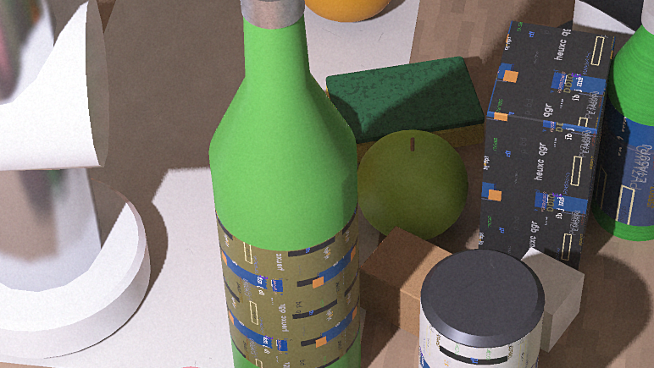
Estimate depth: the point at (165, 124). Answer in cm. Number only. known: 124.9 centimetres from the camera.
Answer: 124.9
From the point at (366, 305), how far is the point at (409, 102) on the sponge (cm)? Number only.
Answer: 18
